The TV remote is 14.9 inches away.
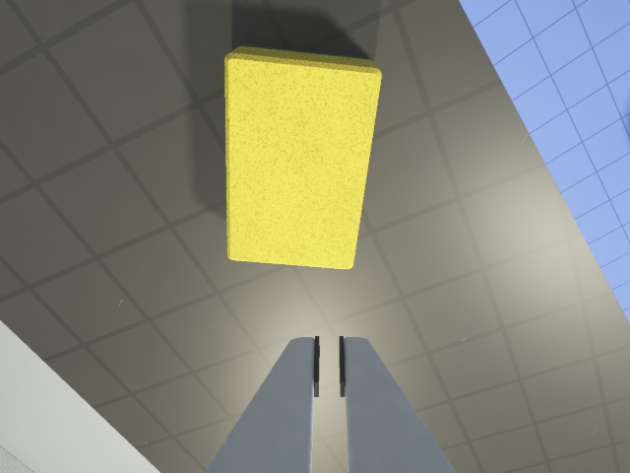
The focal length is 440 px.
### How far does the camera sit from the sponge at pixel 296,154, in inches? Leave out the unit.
8.1

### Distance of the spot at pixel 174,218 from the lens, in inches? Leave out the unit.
10.3

